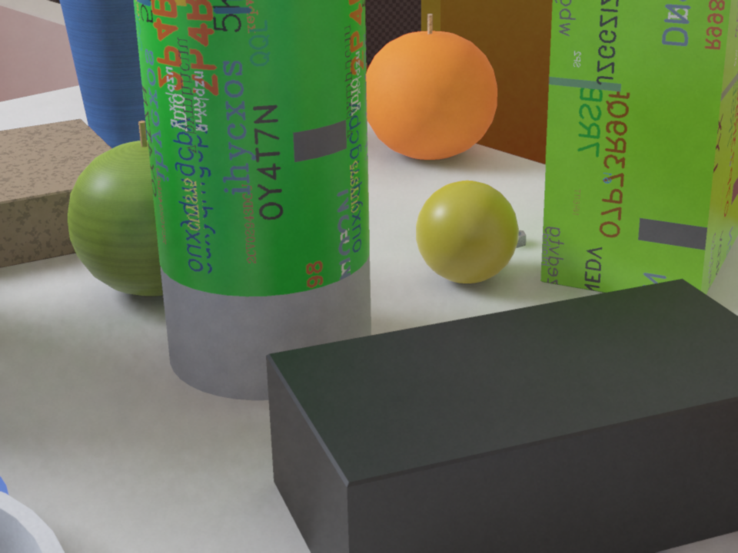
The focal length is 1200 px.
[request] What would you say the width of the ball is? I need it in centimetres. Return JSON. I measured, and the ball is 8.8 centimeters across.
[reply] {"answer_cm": 8.8}
